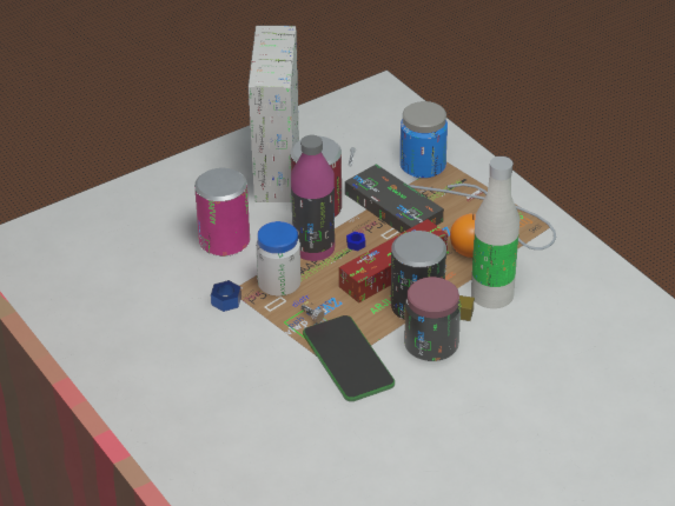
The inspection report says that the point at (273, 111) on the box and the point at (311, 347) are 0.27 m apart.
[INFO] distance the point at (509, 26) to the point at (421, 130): 1.55 m
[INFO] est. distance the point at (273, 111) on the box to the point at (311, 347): 0.27 m
